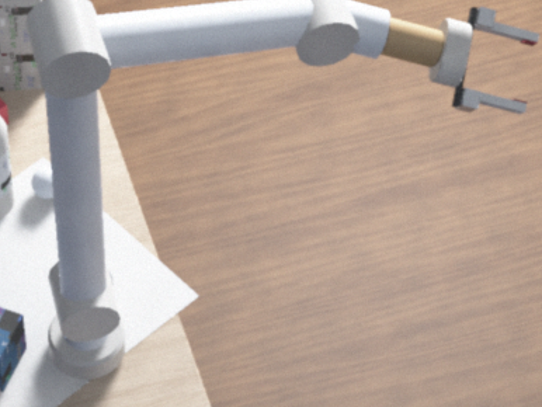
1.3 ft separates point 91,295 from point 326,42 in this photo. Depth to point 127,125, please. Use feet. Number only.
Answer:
11.7
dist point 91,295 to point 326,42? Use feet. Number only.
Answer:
1.3
